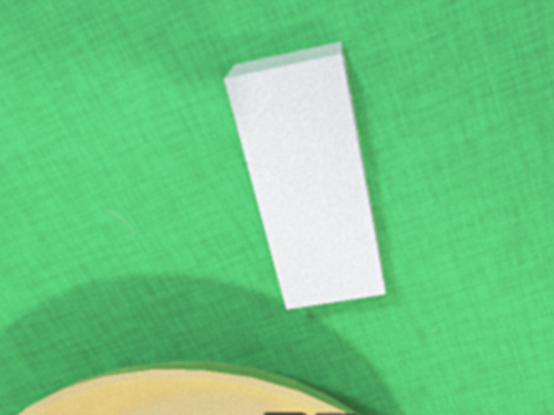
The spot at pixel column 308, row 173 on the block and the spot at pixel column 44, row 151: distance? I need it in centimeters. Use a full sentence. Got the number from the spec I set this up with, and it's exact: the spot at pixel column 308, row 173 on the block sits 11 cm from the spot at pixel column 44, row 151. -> The 3D distance between the spot at pixel column 308, row 173 on the block and the spot at pixel column 44, row 151 comes to 11 cm.
